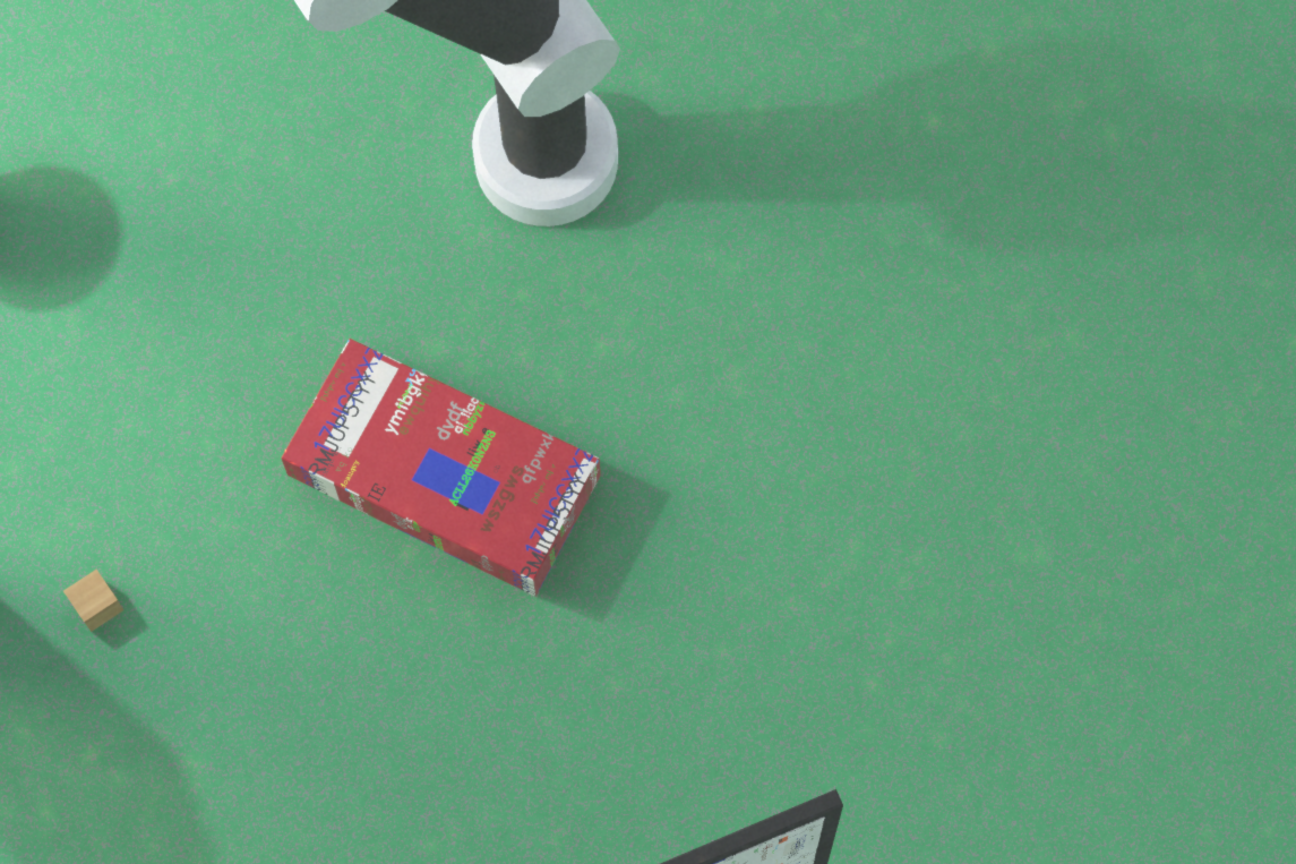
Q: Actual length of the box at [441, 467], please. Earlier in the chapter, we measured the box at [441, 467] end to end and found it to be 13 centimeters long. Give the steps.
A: Actual size = 13.0 cm (from the question)
There's nothing to calculate: the length is 13.0 cm.
